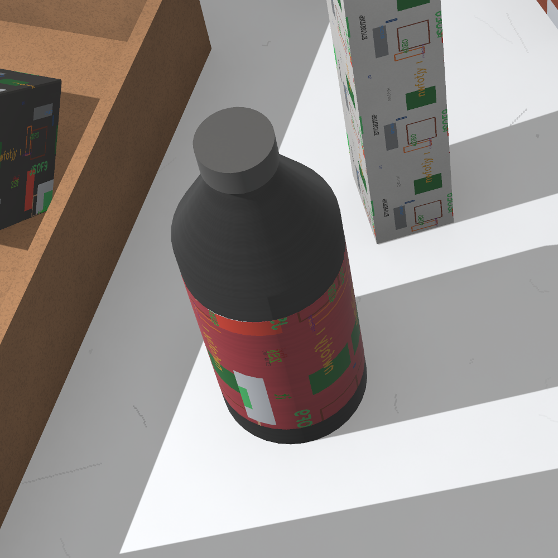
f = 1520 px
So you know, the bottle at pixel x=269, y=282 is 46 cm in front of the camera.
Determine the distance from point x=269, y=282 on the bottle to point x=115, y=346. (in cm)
around 13.5 cm
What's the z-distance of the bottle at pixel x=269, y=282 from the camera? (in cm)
46 cm
